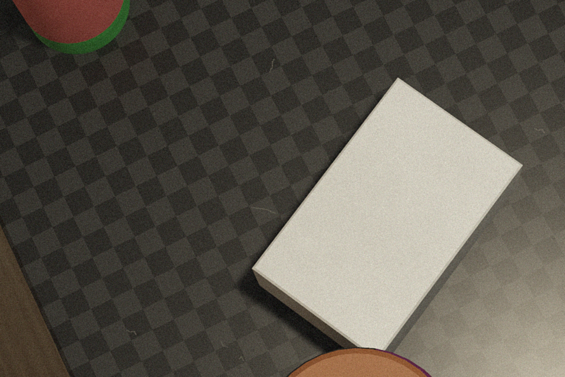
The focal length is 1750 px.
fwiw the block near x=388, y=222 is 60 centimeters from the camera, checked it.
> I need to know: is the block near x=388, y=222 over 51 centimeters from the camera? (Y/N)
Y
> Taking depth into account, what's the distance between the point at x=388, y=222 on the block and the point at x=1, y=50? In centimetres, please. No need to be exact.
approx. 17 centimeters
